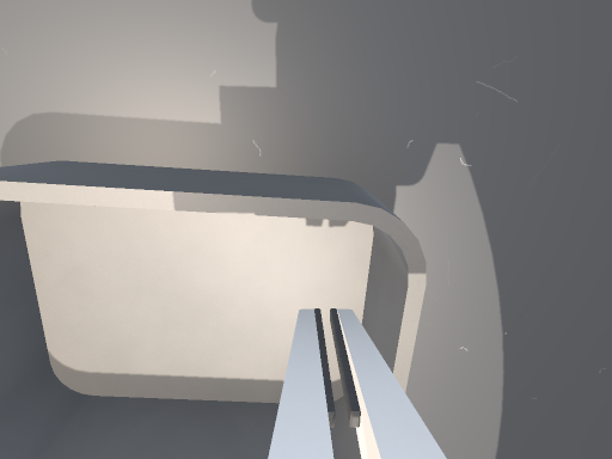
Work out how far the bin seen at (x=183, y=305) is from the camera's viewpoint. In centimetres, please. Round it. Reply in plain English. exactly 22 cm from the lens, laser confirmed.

No need to estimate: it's 22 cm.

